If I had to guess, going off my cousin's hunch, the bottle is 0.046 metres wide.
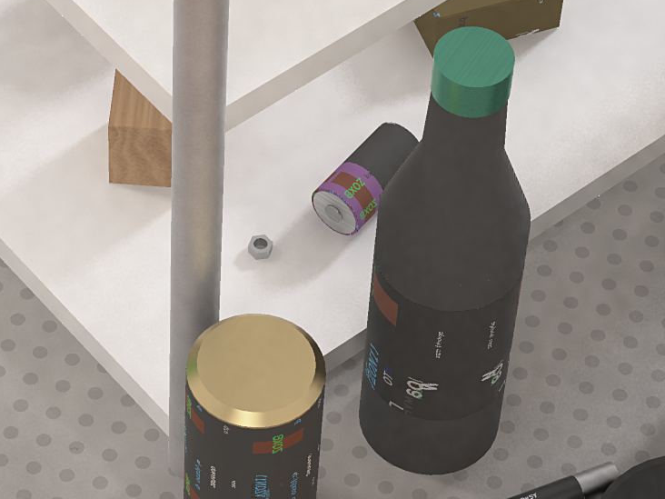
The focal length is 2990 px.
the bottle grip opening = 0.059 metres.
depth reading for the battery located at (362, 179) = 1.309 metres.
